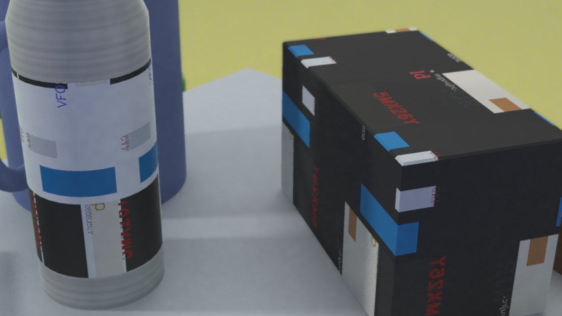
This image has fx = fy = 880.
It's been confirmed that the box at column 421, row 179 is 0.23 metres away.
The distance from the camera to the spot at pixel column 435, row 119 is 0.25 metres.
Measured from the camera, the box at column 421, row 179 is 0.23 metres away.
